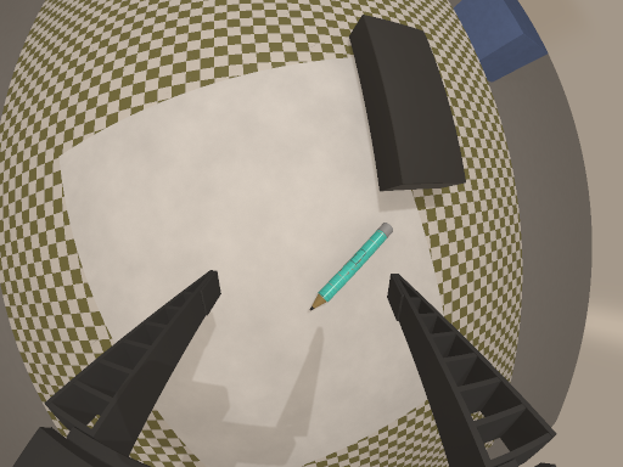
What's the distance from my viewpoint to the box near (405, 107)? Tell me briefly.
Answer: In camera coordinates, the box near (405, 107) has a depth of 24 cm.
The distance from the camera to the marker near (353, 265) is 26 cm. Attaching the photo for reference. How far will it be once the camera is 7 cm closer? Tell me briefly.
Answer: Going by the figure you gave, it's 19 cm.
